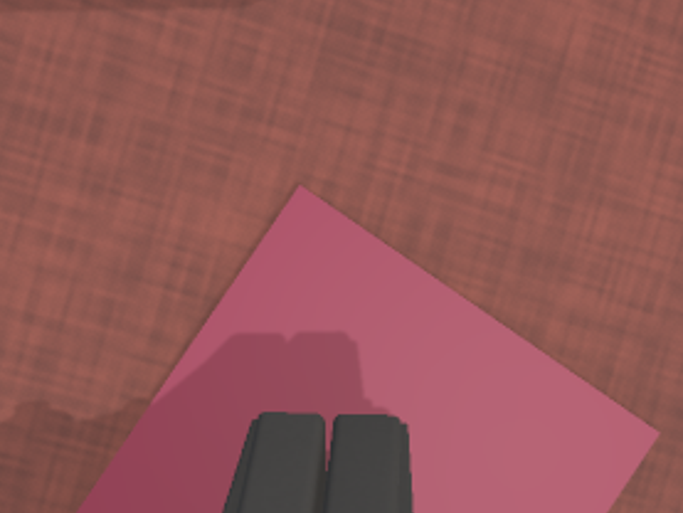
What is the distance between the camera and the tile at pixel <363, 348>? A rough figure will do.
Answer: about 6 inches
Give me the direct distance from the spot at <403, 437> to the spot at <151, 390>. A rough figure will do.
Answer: about 2 inches
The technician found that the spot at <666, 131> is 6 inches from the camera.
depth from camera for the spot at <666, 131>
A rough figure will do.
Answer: 6 inches
